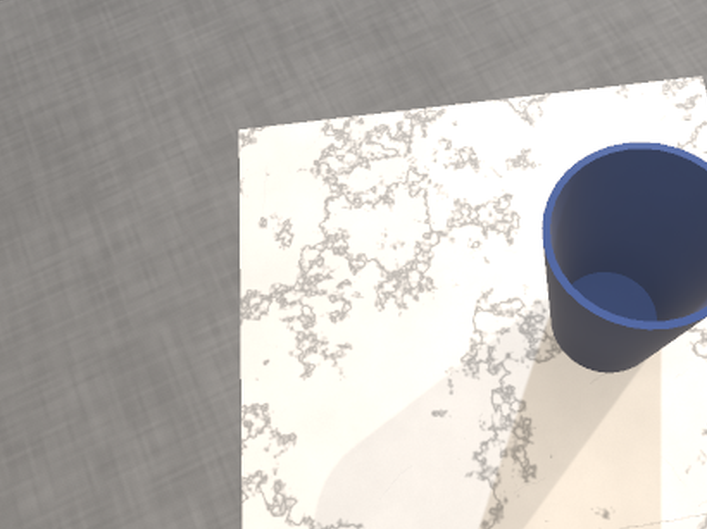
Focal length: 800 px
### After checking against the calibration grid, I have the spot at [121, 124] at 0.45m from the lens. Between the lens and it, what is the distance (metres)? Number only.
0.45

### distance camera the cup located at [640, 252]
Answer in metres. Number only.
0.348

